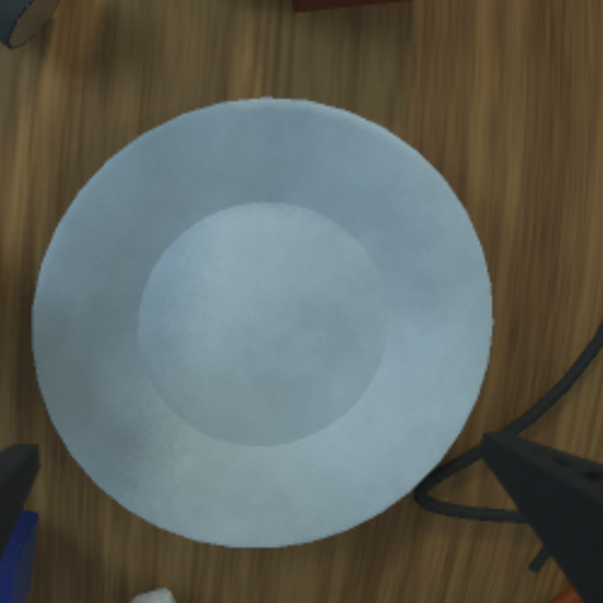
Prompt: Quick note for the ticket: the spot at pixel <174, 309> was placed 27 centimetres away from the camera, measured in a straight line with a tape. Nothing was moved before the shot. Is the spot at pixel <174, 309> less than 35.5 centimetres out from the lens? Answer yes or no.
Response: Yes.

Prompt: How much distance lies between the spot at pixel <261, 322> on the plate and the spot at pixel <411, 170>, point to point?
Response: 8.2 centimetres.

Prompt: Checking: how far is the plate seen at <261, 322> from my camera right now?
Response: 27.6 centimetres.

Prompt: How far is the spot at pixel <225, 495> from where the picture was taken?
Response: 27.8 centimetres.

